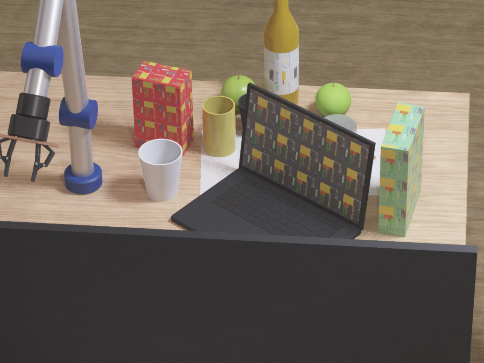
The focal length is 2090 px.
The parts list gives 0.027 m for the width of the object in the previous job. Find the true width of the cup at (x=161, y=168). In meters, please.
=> Just about 0.08 m.
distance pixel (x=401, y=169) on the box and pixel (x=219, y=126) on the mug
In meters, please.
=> It's about 0.47 m.
